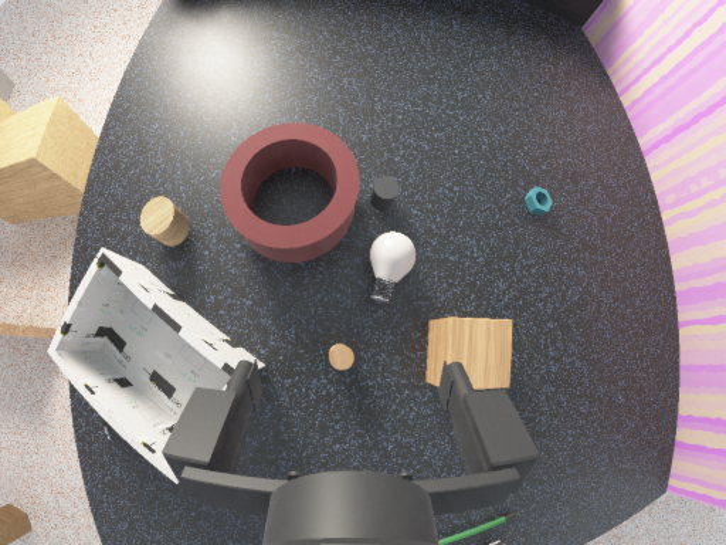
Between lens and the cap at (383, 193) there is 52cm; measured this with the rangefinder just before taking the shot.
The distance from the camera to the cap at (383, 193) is 52cm.
